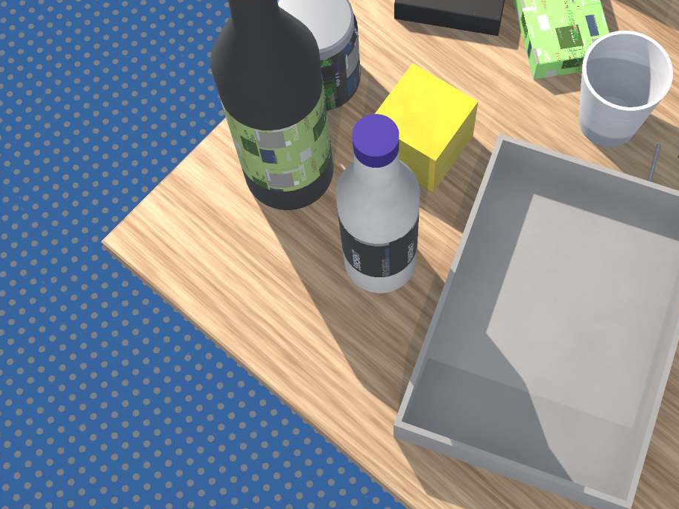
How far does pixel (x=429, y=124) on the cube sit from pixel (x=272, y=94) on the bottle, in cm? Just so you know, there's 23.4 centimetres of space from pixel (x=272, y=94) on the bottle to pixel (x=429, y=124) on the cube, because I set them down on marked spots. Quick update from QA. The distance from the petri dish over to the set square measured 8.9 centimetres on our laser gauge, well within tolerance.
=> 23.4 centimetres
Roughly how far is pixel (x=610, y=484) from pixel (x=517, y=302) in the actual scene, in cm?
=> 21.2 centimetres
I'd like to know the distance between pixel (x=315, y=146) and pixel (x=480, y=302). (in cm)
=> 24.5 centimetres
